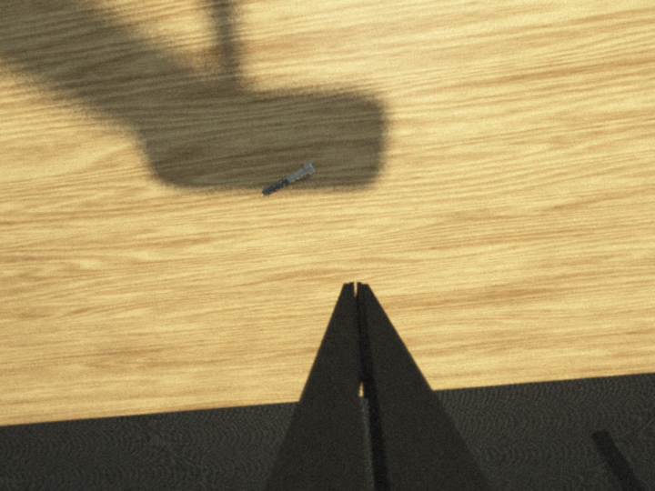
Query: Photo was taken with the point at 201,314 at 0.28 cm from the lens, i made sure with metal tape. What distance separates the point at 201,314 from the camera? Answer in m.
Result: I think there's been a mix-up: it looks like 0.284 m, not 0.28 cm.
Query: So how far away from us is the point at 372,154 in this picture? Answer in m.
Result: 0.2 m
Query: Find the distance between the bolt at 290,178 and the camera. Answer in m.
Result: 0.202 m
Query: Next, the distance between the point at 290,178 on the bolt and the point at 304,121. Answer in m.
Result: 0.033 m
